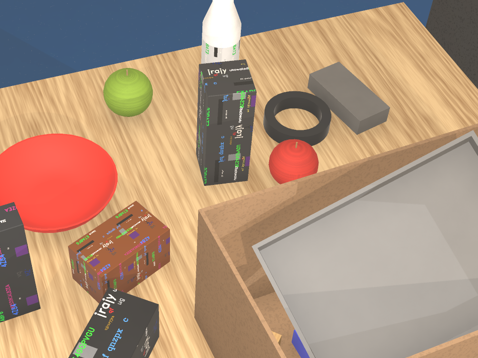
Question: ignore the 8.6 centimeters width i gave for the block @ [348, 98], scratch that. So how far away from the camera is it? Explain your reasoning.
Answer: Real size ~ 7.0 cm
Edges: (333, 112), (362, 82)
Size in pixels = sqrt((362 - 333)**2 + (112 - 82)**2) = 42 px
Focal length ~ 860 px
Distance = focal length * real size / size in pixels = 860 * 7.0 / 42 = 143.3 cm
